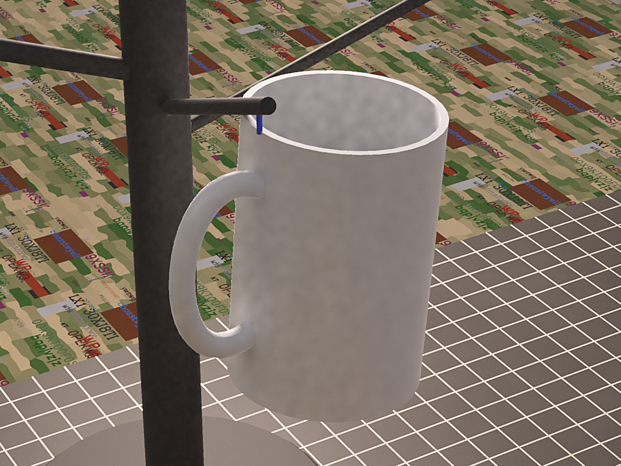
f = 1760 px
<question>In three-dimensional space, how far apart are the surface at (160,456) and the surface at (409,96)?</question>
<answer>~23.5 centimeters</answer>
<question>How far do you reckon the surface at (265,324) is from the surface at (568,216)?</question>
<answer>~49.6 centimeters</answer>
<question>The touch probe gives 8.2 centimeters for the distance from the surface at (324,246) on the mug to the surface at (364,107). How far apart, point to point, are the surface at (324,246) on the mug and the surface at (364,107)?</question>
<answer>8.2 centimeters</answer>
